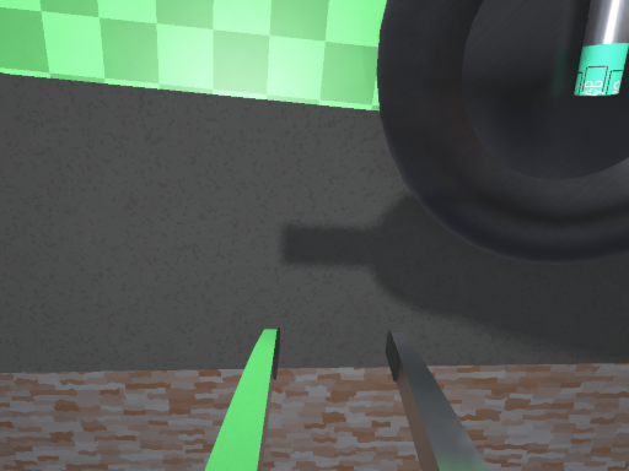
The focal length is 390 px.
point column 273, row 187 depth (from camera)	22.9 cm
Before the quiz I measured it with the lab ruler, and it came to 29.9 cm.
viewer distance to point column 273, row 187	29.9 cm
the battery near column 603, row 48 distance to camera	23.7 cm
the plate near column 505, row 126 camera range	27.5 cm
